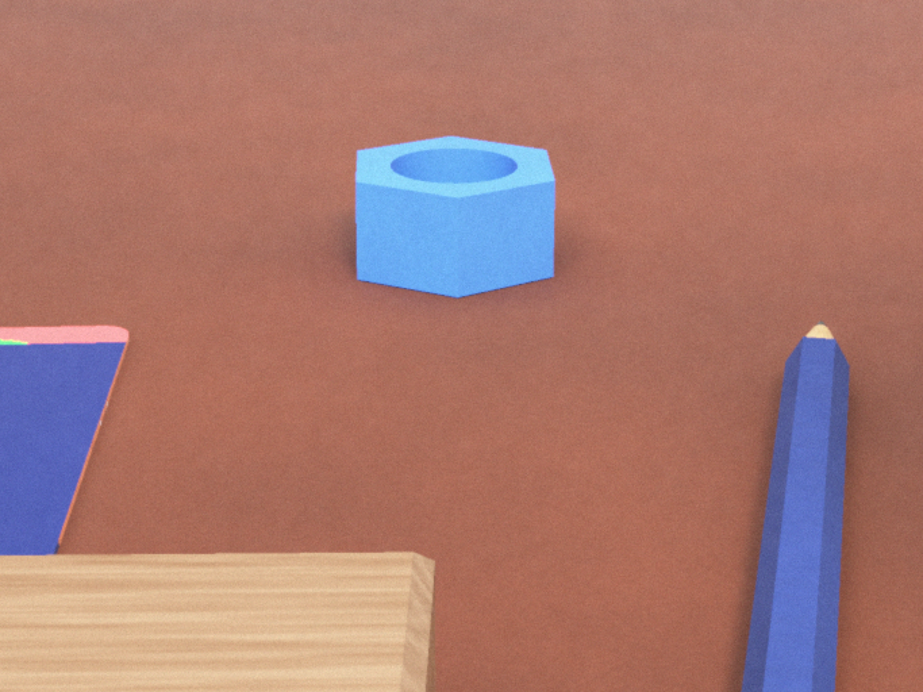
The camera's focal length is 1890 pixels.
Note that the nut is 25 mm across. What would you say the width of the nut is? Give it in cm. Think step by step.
Real size ≈ 2.5 cm, as given
Answer: 2.5 cm
